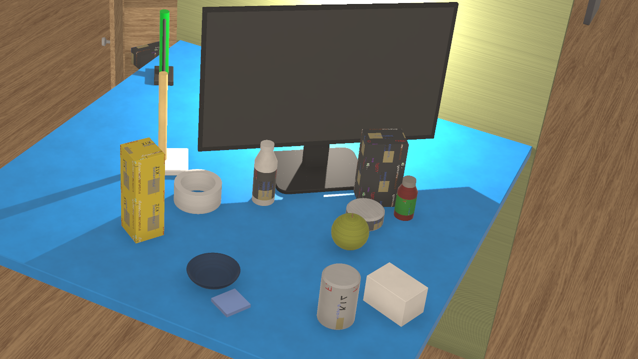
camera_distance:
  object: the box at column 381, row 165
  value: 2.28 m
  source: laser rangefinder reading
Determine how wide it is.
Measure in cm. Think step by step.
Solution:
Distance ≈ 228.0 cm, as given
Edges: (357, 163), (404, 169)
Size in the image = √((404 − 357)² + (169 − 163)²) = 47 px
Focal length ≈ 1030 px
Physical size = distance × size in the image / focal length = 228.0 × 47 / 1030 = 10.4 cm
